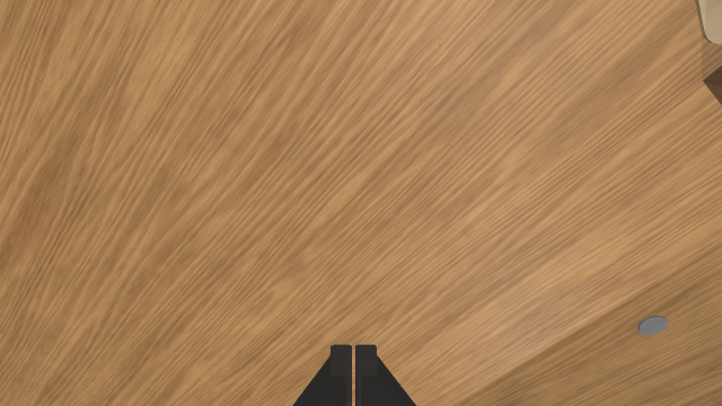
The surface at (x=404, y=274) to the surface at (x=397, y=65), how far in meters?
0.144
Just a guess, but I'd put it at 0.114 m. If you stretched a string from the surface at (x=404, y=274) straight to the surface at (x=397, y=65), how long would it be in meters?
0.144
